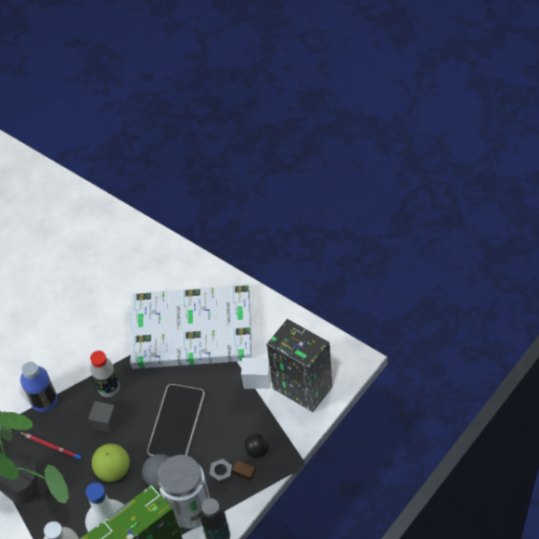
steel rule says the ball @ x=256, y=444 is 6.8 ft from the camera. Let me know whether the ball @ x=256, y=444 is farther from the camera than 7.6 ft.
No.
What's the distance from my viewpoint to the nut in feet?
6.9 ft.
